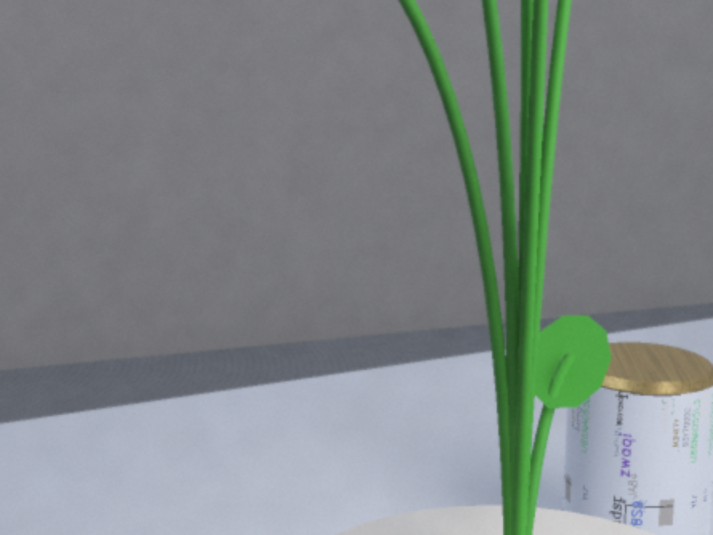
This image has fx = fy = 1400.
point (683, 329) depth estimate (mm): 1148
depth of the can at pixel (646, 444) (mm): 664
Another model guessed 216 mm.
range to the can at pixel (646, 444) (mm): 664
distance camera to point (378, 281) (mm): 3949
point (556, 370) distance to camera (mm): 441
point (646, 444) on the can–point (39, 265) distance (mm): 3085
